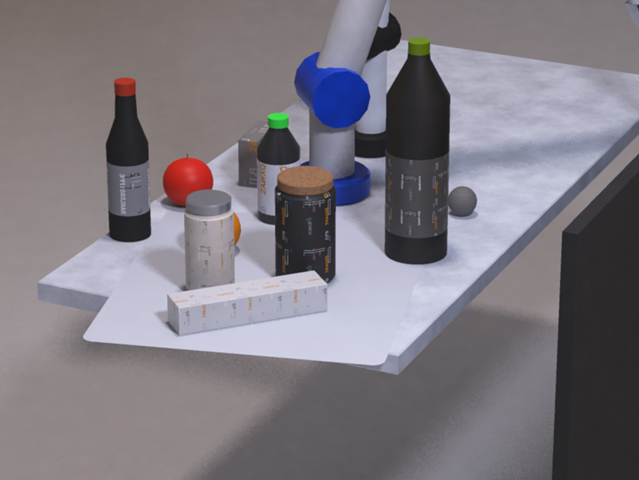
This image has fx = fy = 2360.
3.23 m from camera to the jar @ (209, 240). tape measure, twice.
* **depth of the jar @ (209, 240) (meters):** 3.23
